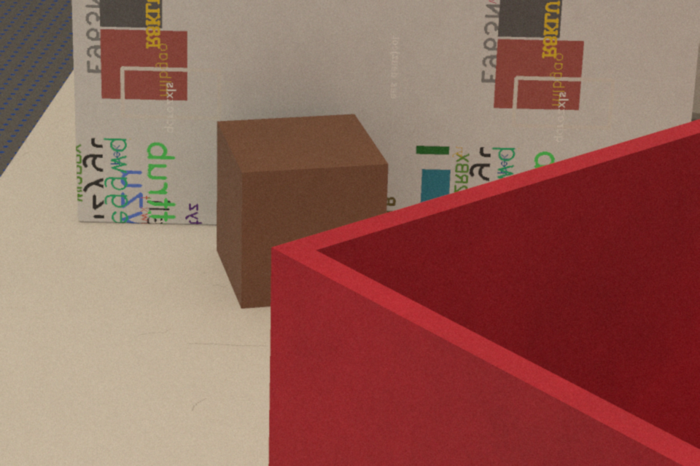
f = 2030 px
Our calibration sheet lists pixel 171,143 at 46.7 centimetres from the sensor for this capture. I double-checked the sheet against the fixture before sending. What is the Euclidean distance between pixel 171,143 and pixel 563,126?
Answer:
I get 9 centimetres.
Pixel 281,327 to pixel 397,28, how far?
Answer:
It comes to 21.4 centimetres.
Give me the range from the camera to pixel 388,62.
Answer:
45.9 centimetres.
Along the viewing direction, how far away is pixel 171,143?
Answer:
46.7 centimetres from the camera.
